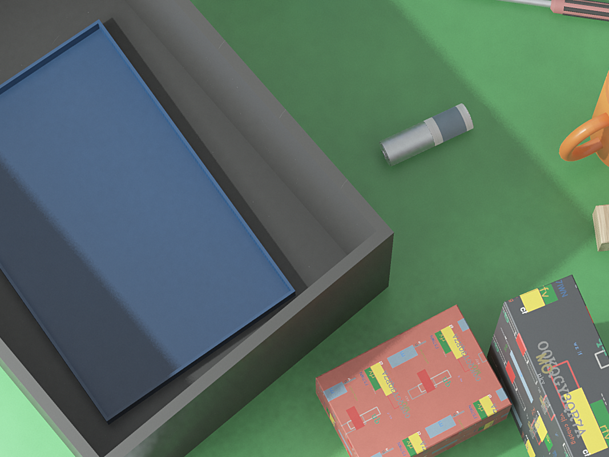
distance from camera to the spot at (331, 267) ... 6ft
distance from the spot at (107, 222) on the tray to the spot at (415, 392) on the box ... 1ft
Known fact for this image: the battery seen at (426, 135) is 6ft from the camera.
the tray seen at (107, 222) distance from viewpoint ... 6ft
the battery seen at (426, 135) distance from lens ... 6ft
